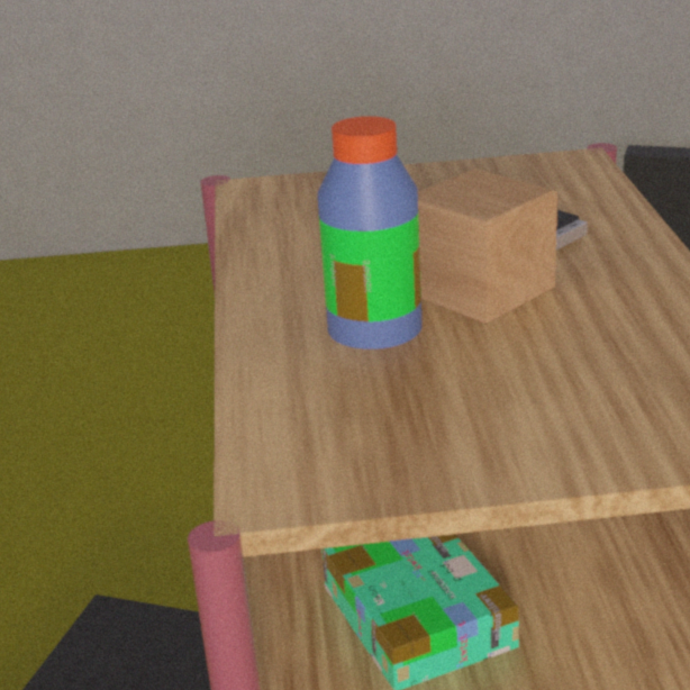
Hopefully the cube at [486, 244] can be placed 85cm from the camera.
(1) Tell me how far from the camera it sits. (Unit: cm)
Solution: 59.2cm.
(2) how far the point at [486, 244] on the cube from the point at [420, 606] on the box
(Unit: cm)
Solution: Roughly 18cm.
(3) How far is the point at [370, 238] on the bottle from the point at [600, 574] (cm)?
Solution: I get 22.8cm.
